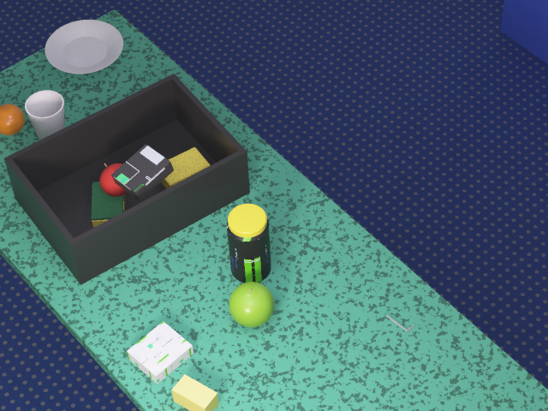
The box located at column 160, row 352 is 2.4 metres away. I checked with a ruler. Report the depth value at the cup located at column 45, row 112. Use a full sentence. The cup located at column 45, row 112 has a depth from the camera of 2.76 metres.
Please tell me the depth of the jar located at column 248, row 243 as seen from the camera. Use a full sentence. In camera coordinates, the jar located at column 248, row 243 has a depth of 2.42 metres.
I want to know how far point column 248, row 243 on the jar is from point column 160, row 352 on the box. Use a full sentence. Taking depth into account, point column 248, row 243 on the jar and point column 160, row 352 on the box are 0.24 metres apart.
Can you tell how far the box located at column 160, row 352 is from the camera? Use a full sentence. The camera is separated from the box located at column 160, row 352 by 2.4 metres.
